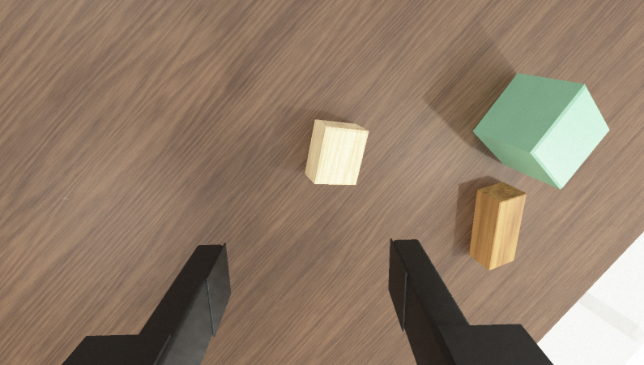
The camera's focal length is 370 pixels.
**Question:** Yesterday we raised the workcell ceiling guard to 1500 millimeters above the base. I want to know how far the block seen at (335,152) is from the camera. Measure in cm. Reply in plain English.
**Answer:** About 22.1 centimeters.

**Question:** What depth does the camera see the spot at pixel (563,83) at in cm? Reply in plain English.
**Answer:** Around 24.6 centimeters.

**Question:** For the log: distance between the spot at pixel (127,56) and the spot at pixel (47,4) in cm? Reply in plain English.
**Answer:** Looks like 3.5 centimeters.

